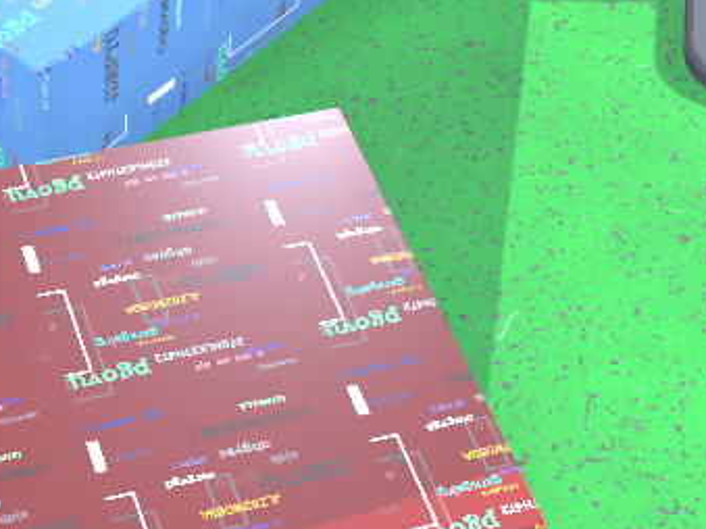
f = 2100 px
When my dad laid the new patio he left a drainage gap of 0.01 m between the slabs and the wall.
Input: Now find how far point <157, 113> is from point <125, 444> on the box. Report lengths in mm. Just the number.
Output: 202
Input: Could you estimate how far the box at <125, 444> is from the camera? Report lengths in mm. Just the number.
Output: 603
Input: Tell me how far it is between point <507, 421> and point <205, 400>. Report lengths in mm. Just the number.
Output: 126
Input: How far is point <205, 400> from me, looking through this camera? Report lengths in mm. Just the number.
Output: 617
